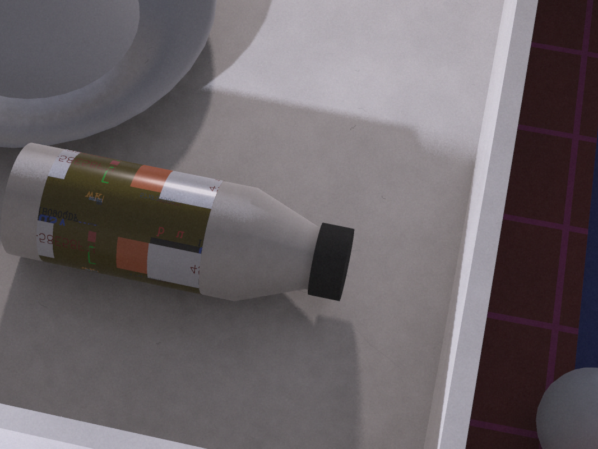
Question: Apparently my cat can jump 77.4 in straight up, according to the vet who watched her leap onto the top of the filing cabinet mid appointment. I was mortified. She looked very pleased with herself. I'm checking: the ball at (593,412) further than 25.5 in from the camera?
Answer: no

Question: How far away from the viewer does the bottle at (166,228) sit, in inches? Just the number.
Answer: 20

